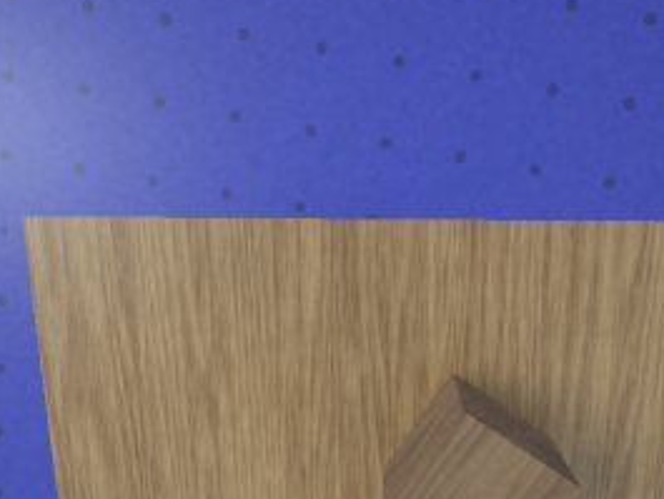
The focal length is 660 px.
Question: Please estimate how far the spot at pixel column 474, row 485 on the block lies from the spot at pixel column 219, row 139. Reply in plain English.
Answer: Between the spot at pixel column 474, row 485 on the block and the spot at pixel column 219, row 139, the distance is 17.9 centimetres.

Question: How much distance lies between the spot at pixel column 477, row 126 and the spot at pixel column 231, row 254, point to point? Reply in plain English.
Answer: The direct distance between the spot at pixel column 477, row 126 and the spot at pixel column 231, row 254 works out to 11.9 centimetres.

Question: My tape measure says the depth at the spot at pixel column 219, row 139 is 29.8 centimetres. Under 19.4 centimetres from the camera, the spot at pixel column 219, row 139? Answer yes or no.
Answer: No.

